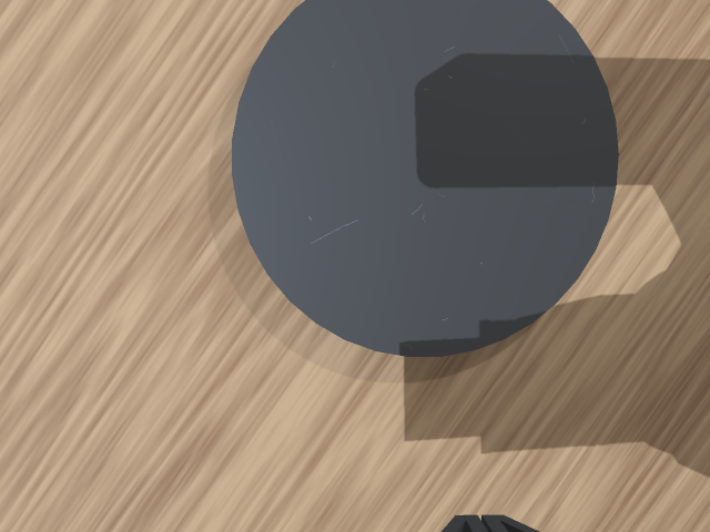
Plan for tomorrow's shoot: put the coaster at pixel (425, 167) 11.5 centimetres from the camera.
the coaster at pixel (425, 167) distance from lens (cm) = 14.4
